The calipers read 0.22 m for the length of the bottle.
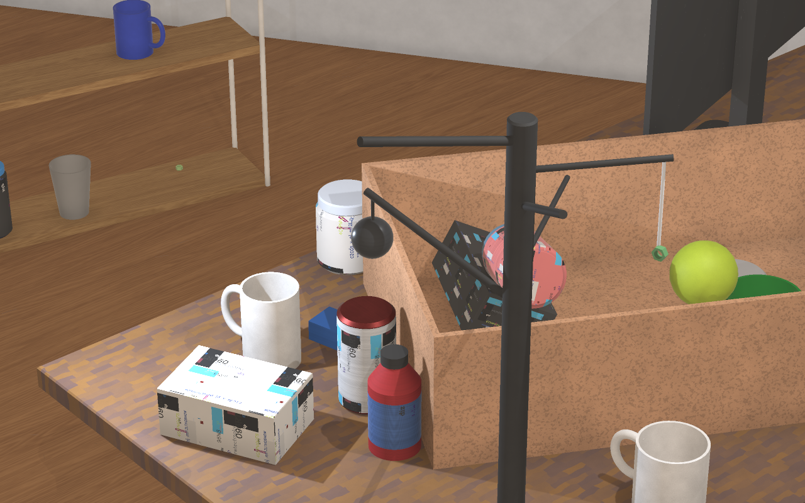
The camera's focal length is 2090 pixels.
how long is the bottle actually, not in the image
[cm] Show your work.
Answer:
True size = 22.0 cm (as stated)
So the length is 22.0 cm.
